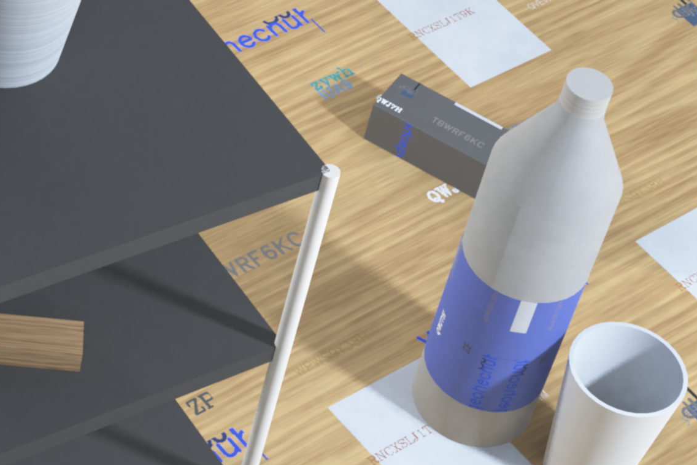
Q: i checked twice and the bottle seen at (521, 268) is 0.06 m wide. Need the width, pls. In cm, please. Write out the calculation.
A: True size ≈ 6.0 cm (your figure)
Answer: 6.0 cm
